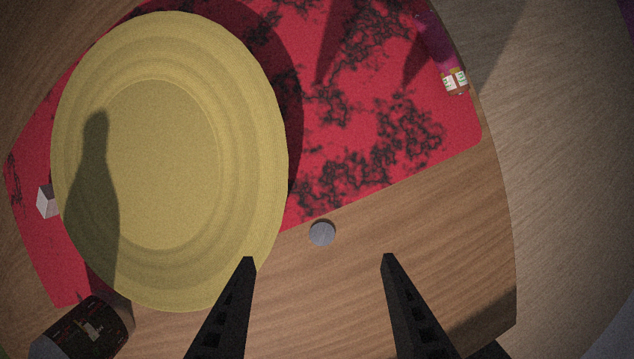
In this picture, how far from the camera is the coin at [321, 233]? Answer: 17.9 centimetres
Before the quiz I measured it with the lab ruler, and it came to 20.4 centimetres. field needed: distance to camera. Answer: 20.4 centimetres
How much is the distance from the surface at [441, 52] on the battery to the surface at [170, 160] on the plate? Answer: 24.1 centimetres
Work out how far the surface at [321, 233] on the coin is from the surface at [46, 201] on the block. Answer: 31.8 centimetres
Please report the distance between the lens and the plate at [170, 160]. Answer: 18.8 centimetres
